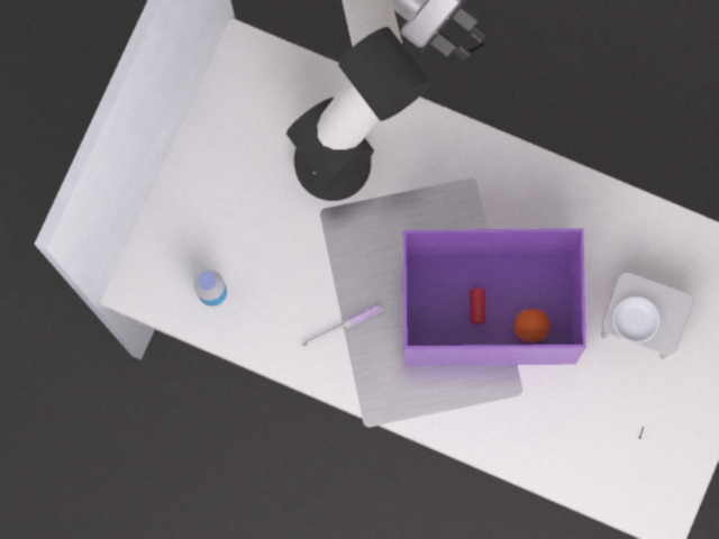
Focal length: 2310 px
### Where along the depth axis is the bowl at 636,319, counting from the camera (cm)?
393cm.

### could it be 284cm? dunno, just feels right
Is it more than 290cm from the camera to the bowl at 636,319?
Yes.

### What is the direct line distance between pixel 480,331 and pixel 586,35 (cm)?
104cm.

